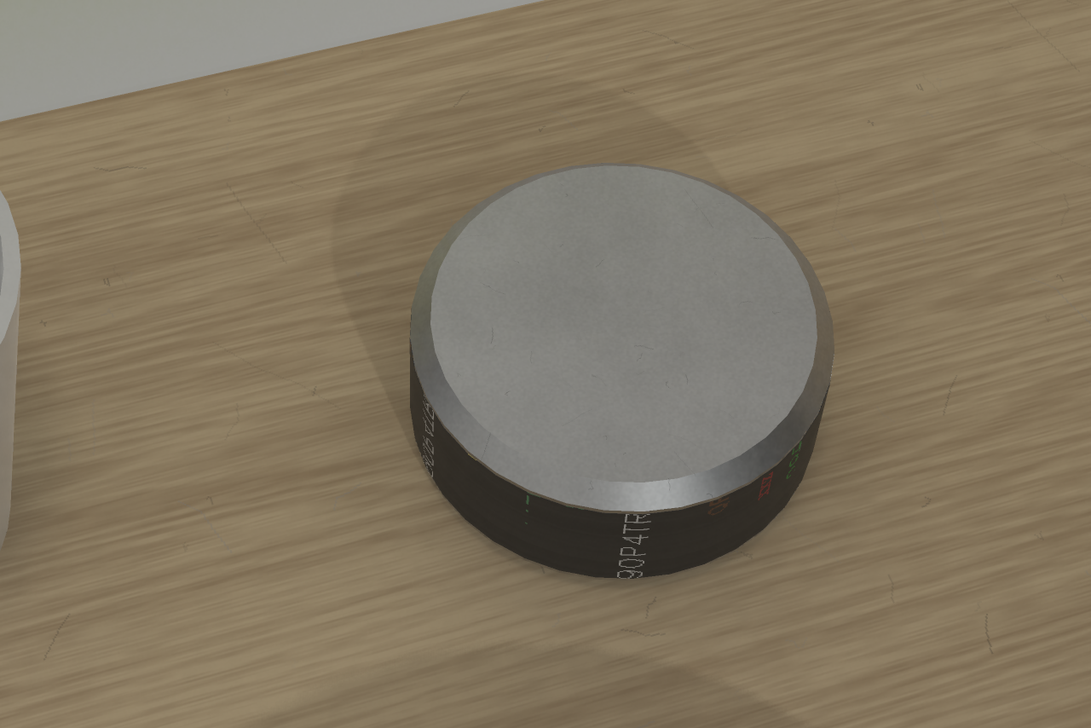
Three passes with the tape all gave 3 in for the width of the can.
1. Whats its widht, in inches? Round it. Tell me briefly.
It's 3 in, as stated.
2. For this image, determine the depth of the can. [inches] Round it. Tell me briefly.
The camera is 17 in from the can.
